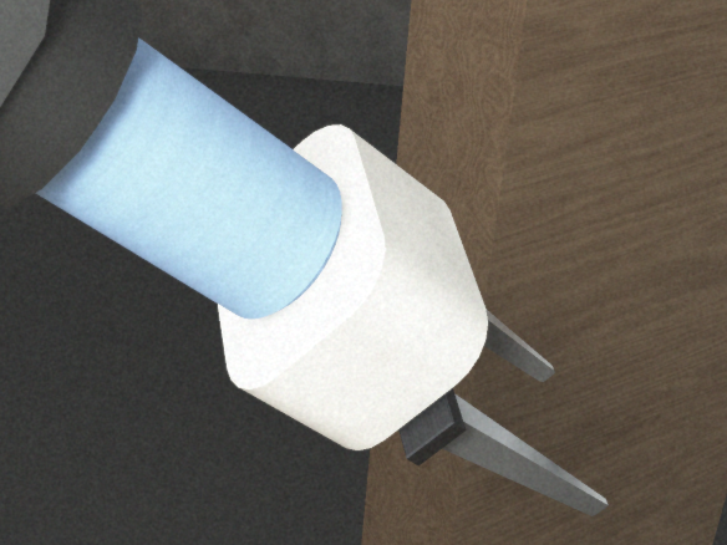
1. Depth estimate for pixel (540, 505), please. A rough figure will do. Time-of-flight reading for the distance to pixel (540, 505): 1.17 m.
1.17 m.
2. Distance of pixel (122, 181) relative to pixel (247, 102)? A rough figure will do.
About 2.37 m.
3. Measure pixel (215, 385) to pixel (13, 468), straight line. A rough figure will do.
About 0.3 m.
